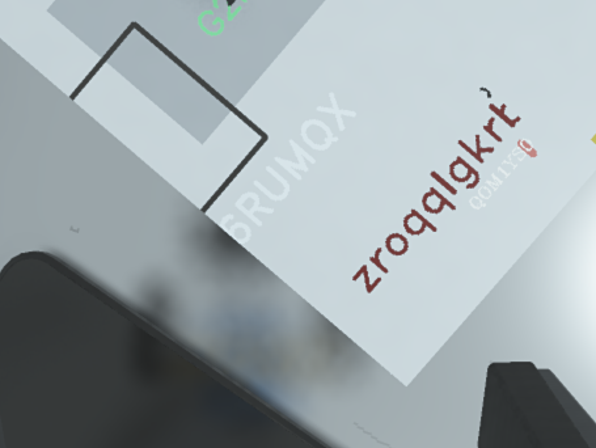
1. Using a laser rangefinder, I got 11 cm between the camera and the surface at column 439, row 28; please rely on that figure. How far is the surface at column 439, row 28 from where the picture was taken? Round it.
11 cm
